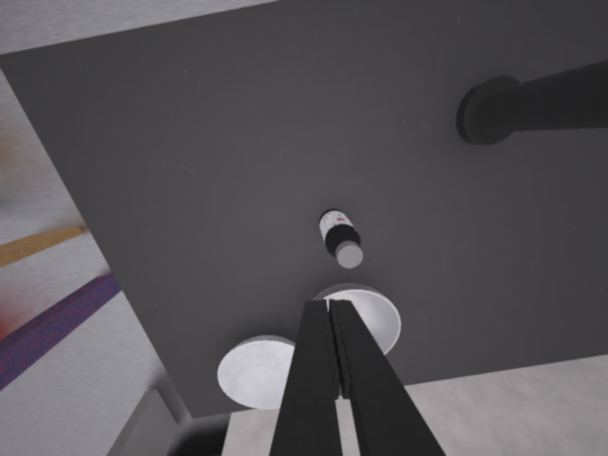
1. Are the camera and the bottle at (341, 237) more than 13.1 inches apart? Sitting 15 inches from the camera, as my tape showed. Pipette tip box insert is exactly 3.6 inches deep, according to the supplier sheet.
yes
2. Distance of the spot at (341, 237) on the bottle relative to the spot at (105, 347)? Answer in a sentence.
The segment joining the spot at (341, 237) on the bottle and the spot at (105, 347) has a length of 114.1 inches.
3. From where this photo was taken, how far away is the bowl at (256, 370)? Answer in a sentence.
The distance from the camera to the bowl at (256, 370) is 26.7 inches.
